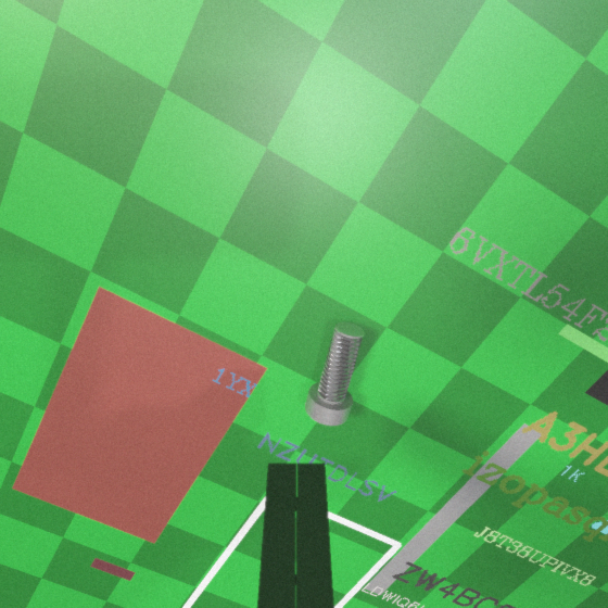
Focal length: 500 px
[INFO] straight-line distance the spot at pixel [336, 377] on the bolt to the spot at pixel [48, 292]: 7.9 centimetres
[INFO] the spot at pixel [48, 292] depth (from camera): 13.2 centimetres
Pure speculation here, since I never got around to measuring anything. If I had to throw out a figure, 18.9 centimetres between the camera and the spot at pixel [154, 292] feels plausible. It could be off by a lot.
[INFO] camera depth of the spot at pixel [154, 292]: 13.1 centimetres
